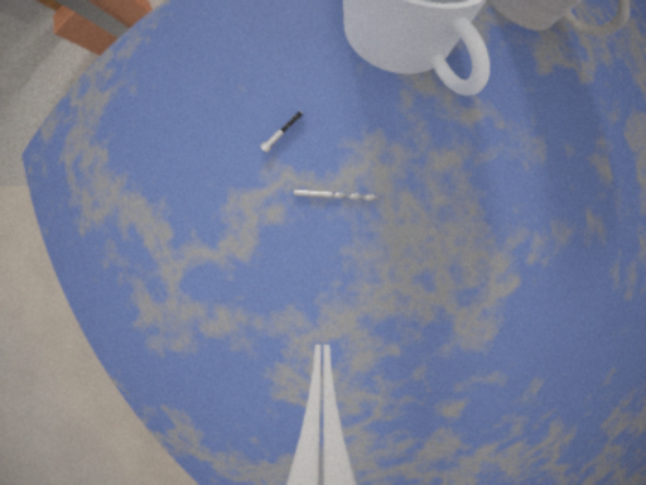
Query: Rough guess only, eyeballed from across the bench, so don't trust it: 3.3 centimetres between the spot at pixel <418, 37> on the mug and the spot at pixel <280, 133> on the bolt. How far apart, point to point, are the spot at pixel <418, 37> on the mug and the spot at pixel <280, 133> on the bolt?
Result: ~11 centimetres.
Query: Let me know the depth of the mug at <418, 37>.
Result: ~13.3 centimetres.
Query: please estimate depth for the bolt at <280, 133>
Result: ~19.5 centimetres.
